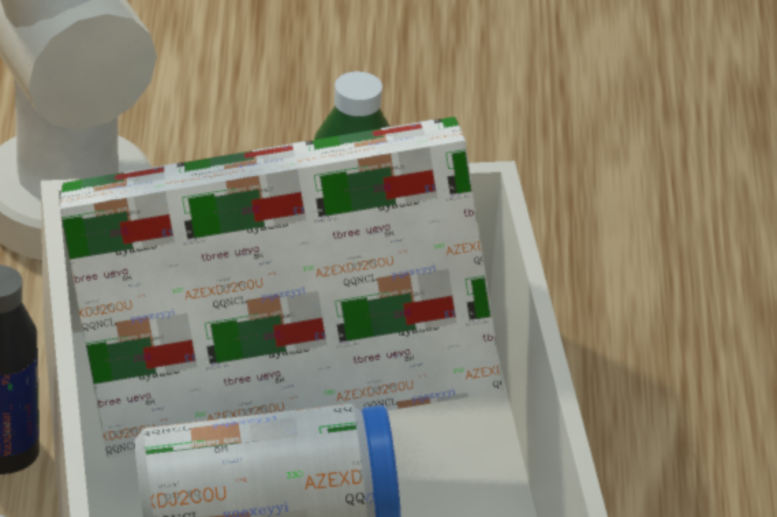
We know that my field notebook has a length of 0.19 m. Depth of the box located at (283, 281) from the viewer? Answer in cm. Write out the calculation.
Actual size ≈ 23.9 cm
Opposite edges: (83, 320), (481, 253)
Size in the image = sqrt((481 - 83)^2 + (320 - 253)^2) = 404 px
Focal length ≈ 3400 px
Depth = focal length * actual size / size in the image = 3400 * 23.9 / 404 = 201.1 cm
